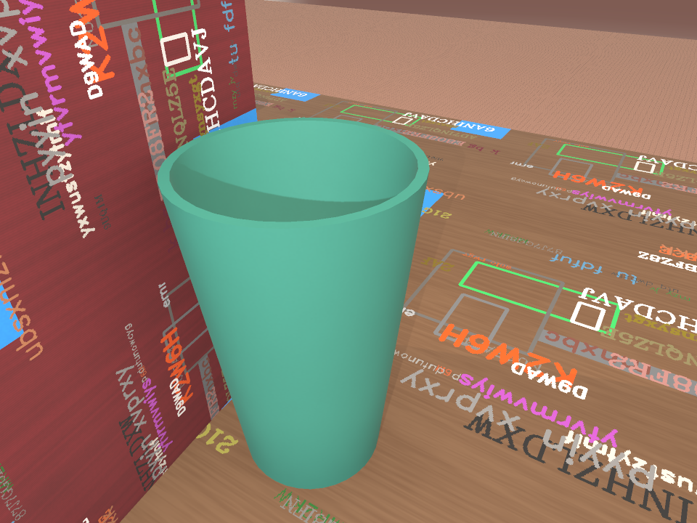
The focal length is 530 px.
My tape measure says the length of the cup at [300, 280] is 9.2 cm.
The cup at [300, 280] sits 10.3 cm from the camera.
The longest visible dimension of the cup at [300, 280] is 9.2 cm.
